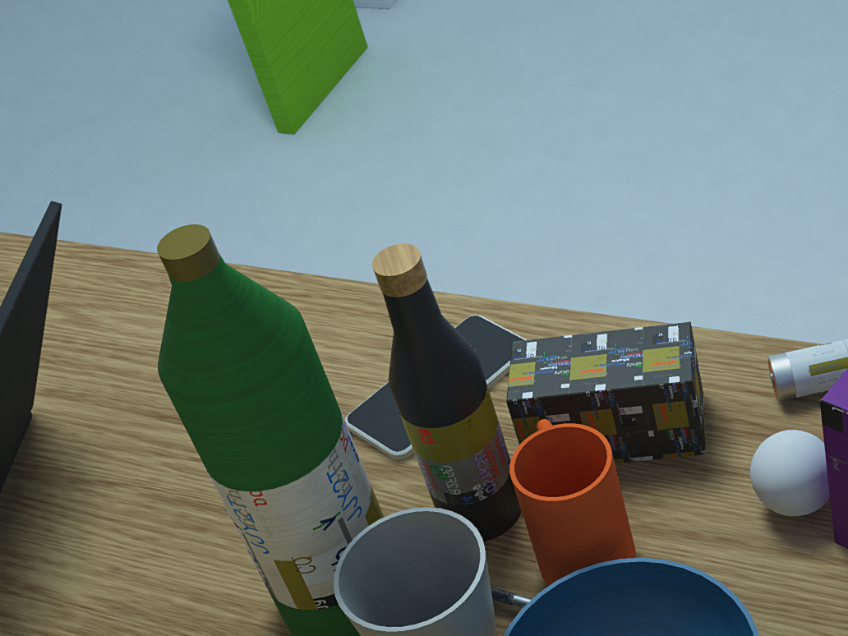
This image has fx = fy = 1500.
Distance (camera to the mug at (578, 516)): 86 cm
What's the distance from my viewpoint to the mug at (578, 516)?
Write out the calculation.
Depth ≈ 86.0 cm, as given
So the depth is 86.0 cm.
